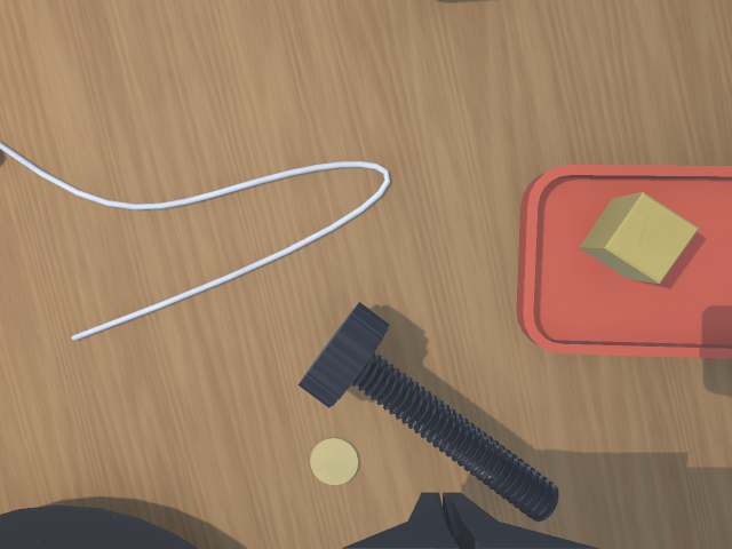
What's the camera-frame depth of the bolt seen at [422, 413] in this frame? 20.5 cm
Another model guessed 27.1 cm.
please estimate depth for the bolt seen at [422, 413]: 20.5 cm
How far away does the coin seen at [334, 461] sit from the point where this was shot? 24 cm
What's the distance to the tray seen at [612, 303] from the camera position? 22.6 cm
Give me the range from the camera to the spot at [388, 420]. 23.9 cm
